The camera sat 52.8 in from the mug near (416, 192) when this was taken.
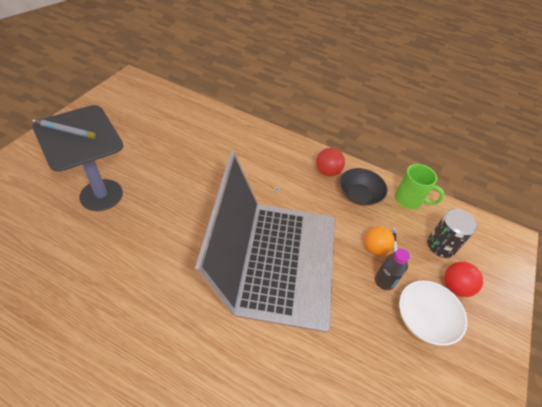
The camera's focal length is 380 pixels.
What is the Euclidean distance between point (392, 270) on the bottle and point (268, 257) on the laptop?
approx. 14.8 in
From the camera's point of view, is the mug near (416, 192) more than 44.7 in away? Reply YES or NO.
YES
